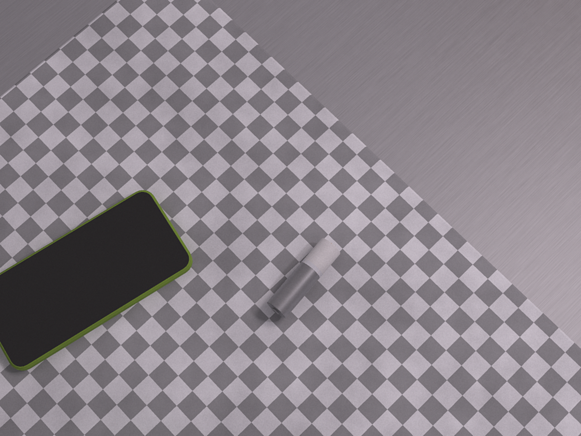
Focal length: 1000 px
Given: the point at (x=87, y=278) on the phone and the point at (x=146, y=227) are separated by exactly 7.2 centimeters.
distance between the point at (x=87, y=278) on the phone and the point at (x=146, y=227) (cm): 7.2
